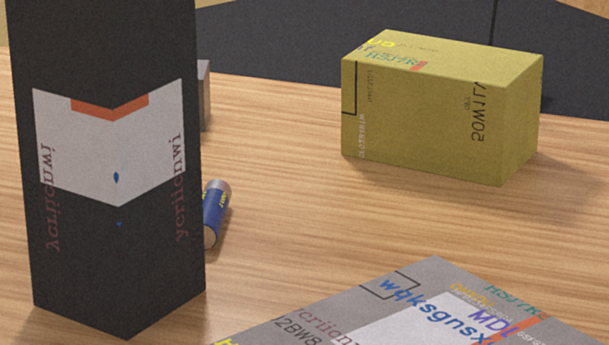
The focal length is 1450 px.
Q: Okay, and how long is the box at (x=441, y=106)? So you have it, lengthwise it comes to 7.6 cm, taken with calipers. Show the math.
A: Real size ≈ 7.6 cm (from the question)
No estimate is needed, so the answer is 7.6 cm.
